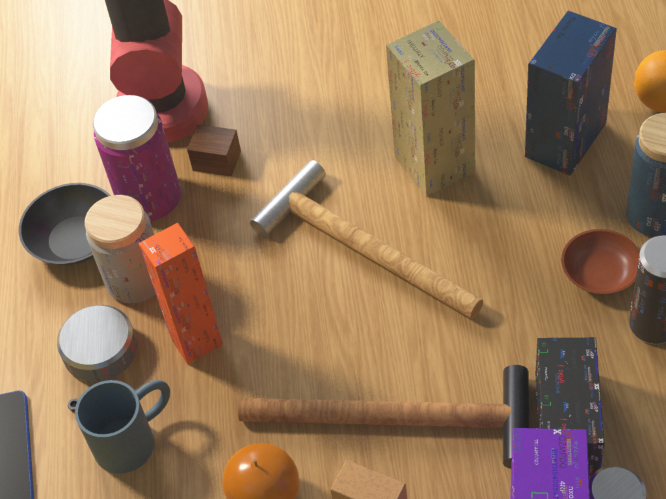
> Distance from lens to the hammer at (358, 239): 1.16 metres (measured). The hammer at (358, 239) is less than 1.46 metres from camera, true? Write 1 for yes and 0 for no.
1
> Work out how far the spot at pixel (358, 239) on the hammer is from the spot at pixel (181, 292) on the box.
0.18 metres
